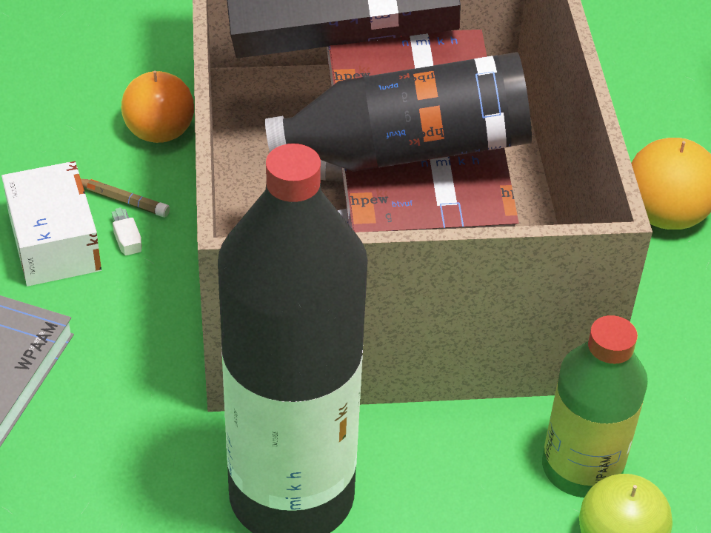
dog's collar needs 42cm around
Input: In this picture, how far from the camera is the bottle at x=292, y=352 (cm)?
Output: 88
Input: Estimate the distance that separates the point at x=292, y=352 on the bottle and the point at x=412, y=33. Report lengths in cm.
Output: 40.1
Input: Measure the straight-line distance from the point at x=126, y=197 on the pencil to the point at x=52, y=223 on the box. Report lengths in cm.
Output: 8.9
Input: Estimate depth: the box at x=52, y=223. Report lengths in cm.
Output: 116.5
